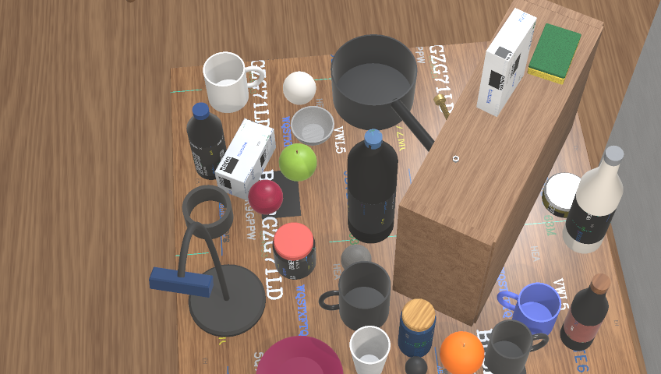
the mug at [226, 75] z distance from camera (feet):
7.6
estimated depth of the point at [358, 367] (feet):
6.4
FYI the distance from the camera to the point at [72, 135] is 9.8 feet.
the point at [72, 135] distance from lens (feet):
9.8
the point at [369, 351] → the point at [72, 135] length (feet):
4.3
